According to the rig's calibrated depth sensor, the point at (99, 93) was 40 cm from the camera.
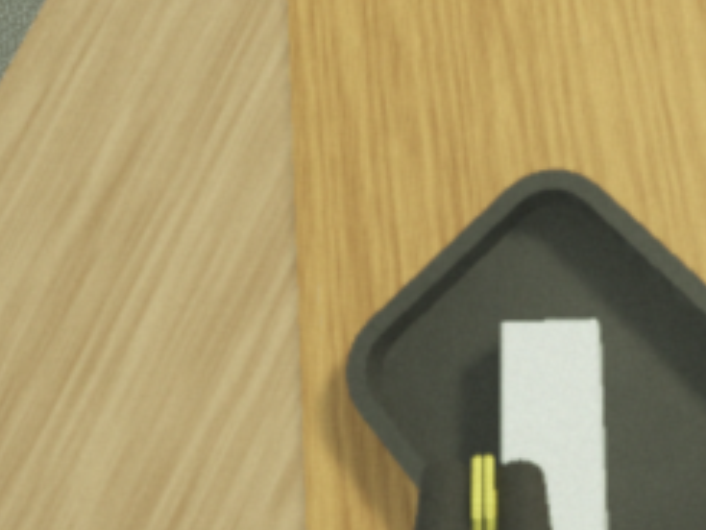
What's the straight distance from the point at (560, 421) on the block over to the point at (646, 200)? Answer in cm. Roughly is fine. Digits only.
10
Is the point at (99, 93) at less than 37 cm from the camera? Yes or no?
No.
